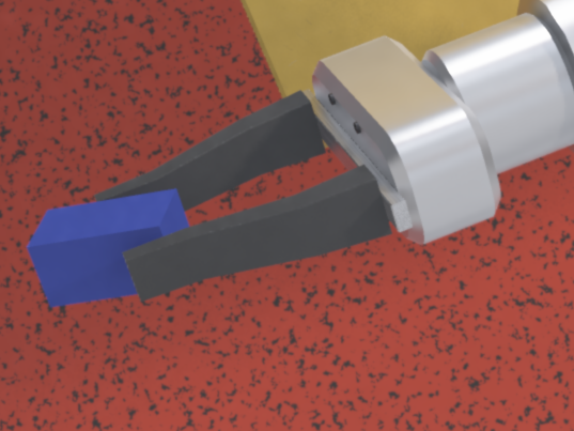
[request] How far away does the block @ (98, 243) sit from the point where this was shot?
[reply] roughly 75.1 centimeters
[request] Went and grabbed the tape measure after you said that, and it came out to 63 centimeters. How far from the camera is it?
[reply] 63 centimeters
